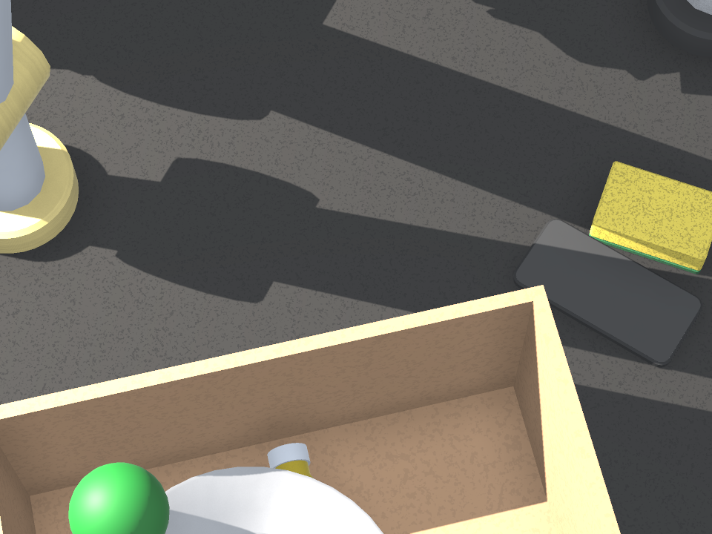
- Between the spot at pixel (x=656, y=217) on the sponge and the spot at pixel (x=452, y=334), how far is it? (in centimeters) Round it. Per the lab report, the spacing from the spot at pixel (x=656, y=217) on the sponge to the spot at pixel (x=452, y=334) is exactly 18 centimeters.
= 18
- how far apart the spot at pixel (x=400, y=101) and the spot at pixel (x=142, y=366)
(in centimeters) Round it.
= 23
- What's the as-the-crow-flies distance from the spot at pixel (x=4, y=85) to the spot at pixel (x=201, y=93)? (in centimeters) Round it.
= 19
